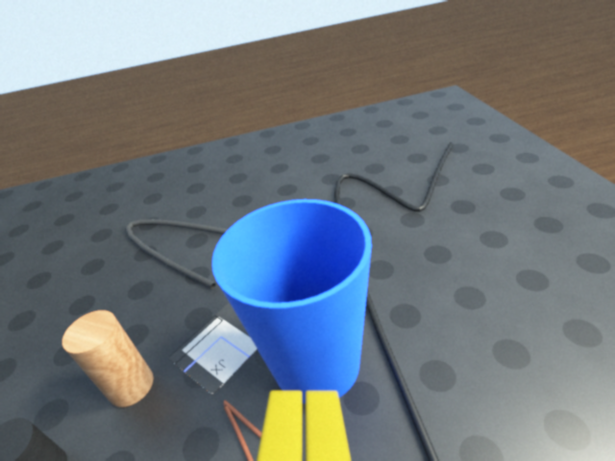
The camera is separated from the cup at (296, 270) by 285 mm.
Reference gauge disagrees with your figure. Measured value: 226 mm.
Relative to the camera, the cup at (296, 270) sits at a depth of 226 mm.
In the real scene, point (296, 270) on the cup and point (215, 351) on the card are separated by 76 mm, point to point.
